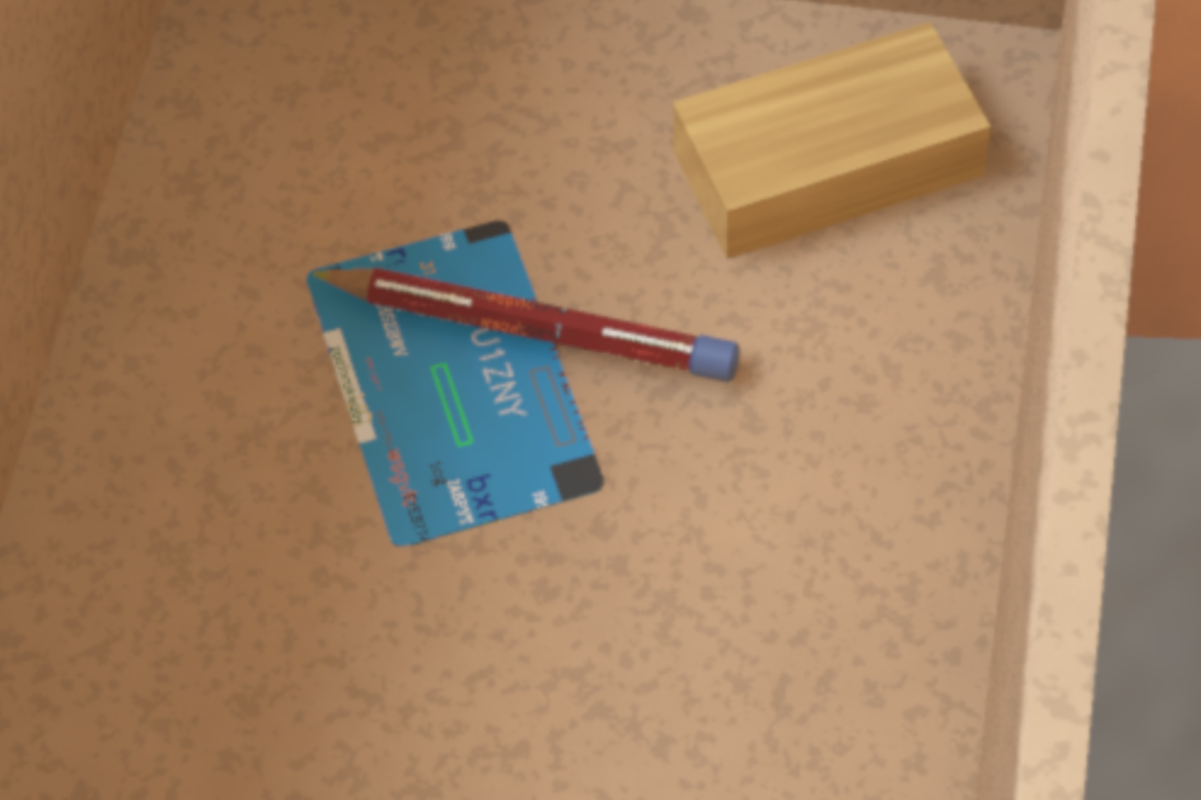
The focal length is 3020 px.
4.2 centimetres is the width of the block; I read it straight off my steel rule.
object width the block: 4.2 centimetres
